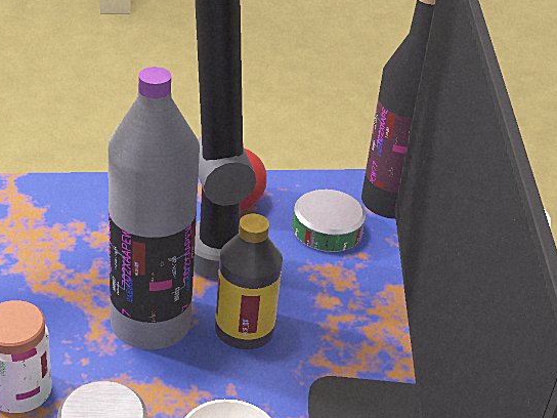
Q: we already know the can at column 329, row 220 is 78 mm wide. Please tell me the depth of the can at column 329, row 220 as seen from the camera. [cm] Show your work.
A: Real span = 7.8 cm (your figure)
Edges: (293, 220), (363, 220)
Span in the image = 363 - 293 = 70 px
Focal length: about 1010 px
Distance from the camera = focal length * real span / span in the image = 1010 * 7.8 / 70 = 112.5 cm
